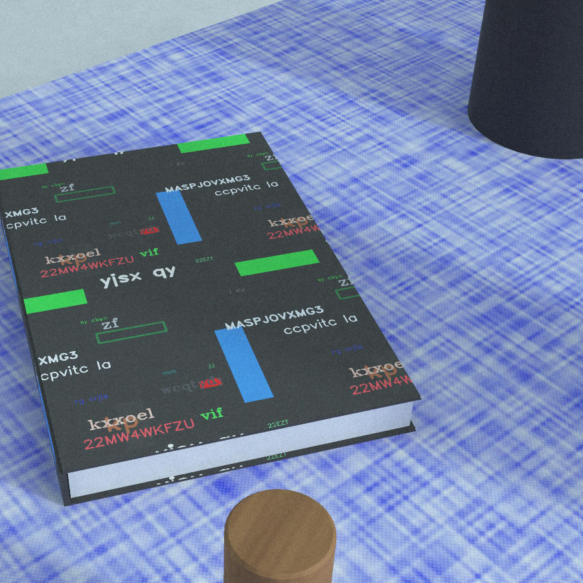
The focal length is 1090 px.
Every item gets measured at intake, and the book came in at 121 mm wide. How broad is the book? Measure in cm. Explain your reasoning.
Actual size: about 12.1 cm, as given
No estimate is needed, so the answer is 12.1 cm.
